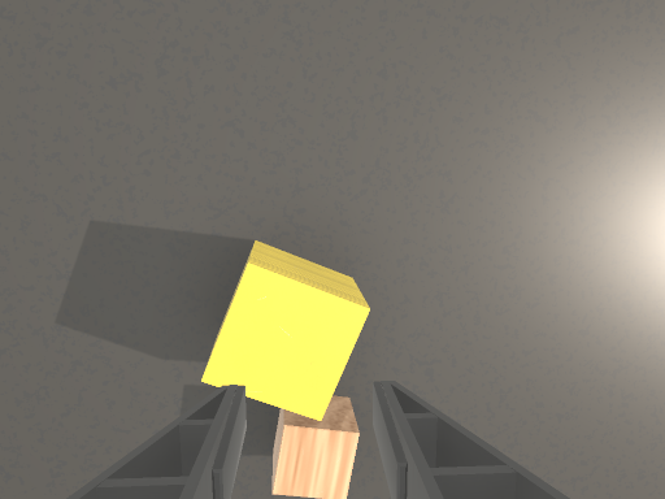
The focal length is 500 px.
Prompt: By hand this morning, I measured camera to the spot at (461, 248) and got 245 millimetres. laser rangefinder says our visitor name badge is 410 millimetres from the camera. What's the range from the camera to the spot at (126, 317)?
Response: Around 235 millimetres

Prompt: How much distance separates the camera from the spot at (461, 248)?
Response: 245 millimetres

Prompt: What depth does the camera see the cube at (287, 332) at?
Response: Around 191 millimetres

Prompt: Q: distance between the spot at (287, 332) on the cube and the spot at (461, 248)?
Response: Around 102 millimetres

